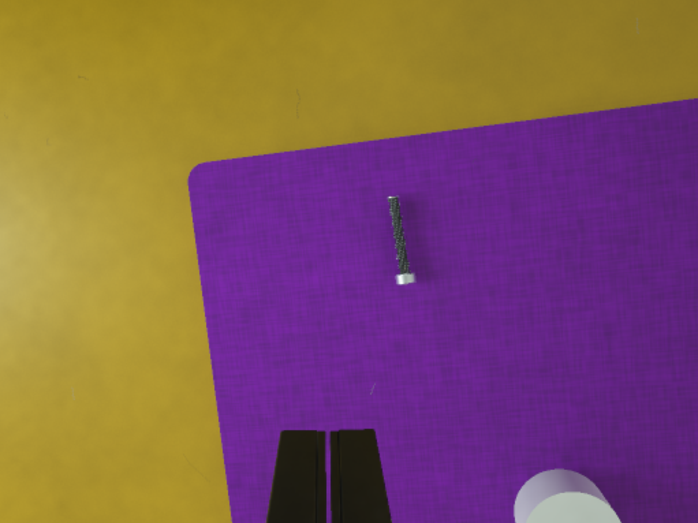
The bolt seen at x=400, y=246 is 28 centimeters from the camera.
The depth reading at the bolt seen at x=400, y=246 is 28 centimeters.
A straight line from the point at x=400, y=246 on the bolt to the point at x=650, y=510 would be 17 centimeters long.
